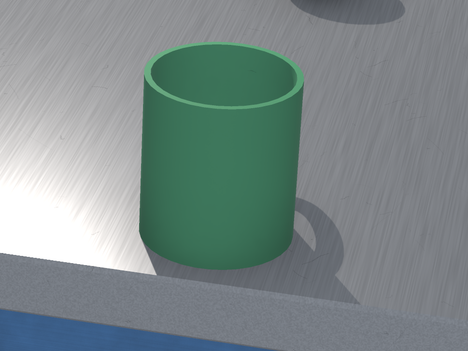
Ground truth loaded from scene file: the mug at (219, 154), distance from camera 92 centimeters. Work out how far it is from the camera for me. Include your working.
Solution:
Depth = 92.0 cm (your figure)
No estimate is needed, so the answer is 92.0 cm.
